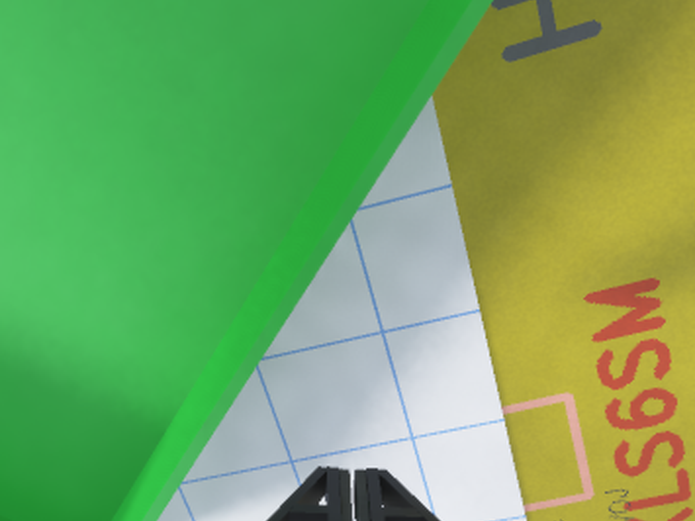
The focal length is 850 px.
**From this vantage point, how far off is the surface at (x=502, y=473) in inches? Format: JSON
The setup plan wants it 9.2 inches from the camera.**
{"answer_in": 7.1}

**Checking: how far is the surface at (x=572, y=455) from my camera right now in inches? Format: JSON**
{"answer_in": 7.1}

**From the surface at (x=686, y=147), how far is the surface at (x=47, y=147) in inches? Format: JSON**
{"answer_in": 4.3}

